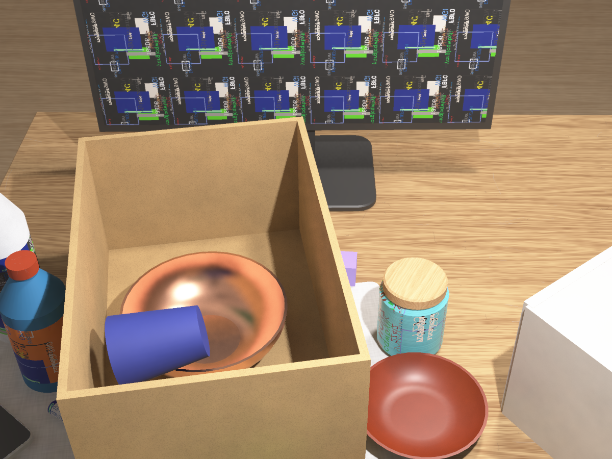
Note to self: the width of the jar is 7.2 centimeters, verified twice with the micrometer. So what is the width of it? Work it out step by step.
Real size = 7.2 cm (as stated)
There's nothing to calculate: the width is 7.2 cm.
